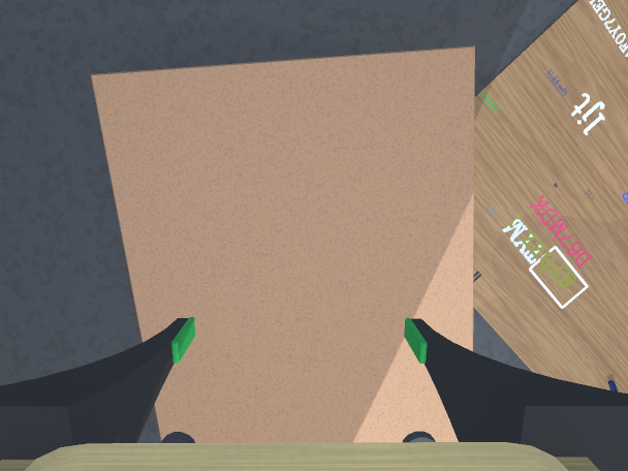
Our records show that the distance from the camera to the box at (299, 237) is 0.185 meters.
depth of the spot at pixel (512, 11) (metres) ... 0.214
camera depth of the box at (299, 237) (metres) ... 0.185
